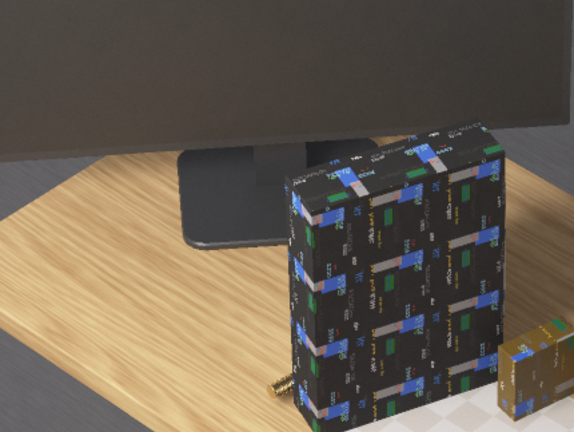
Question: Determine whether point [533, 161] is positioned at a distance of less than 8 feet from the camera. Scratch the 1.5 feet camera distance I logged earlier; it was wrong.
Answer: no

